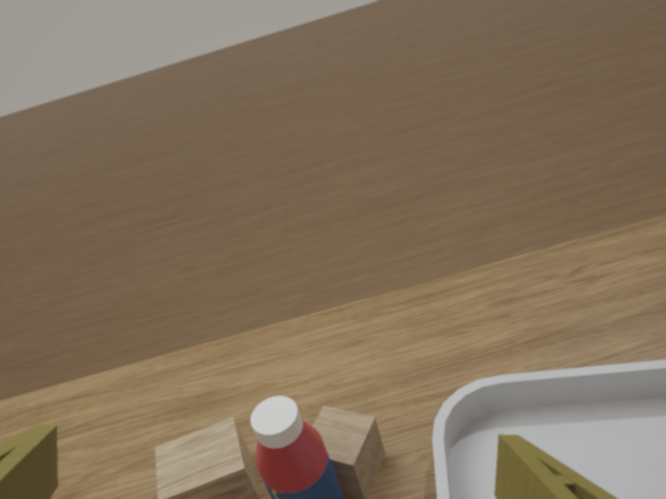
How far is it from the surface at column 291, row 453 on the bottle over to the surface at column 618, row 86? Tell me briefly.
Looks like 240.1cm.
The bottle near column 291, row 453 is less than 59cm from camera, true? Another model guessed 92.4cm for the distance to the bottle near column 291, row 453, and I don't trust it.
Yes.
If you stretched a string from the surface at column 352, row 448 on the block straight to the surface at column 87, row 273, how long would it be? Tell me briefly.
Around 193.2cm.
